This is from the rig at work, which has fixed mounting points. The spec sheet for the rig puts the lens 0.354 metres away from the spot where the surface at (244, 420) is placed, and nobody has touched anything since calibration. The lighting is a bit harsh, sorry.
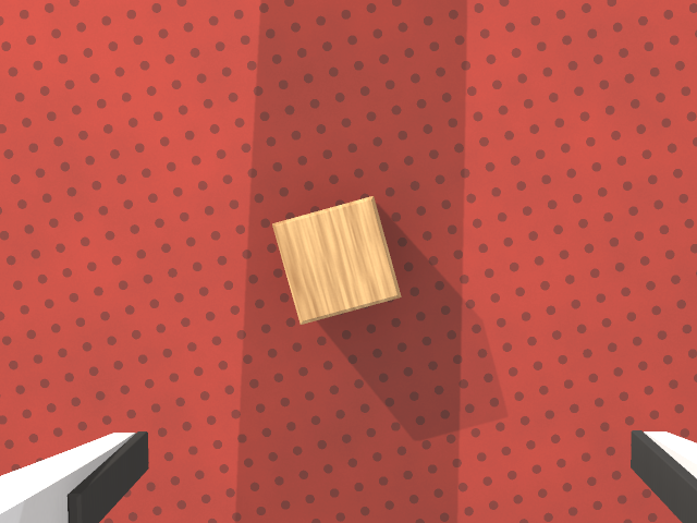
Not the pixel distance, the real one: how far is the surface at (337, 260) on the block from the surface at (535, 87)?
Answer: approx. 0.126 metres
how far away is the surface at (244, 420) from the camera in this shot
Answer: 0.354 metres
